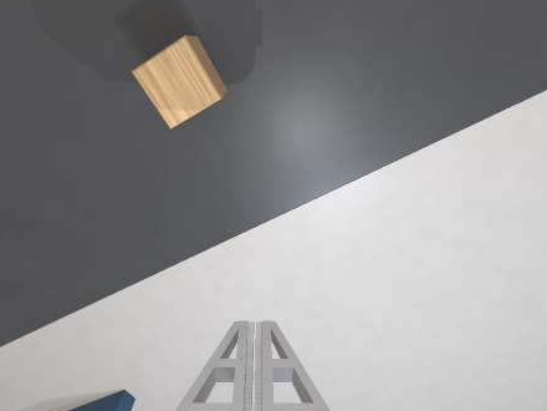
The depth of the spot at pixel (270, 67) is 283 millimeters.
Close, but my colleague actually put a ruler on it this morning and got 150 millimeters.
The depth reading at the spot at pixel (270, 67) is 150 millimeters.
